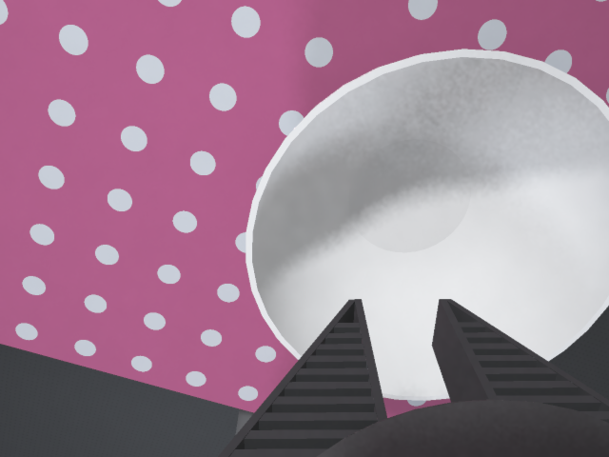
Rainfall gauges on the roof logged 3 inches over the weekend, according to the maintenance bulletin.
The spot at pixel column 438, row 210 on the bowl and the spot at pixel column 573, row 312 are 3.7 inches apart.
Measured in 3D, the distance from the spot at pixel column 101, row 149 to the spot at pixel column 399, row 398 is 9 inches.
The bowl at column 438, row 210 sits 11.7 inches from the camera.
